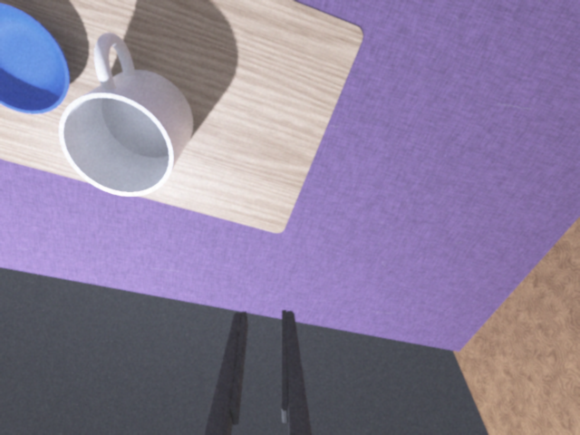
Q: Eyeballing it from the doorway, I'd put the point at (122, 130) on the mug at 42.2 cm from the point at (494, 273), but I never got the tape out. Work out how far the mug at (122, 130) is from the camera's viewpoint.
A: 36.7 cm
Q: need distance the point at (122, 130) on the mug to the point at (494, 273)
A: 48.8 cm
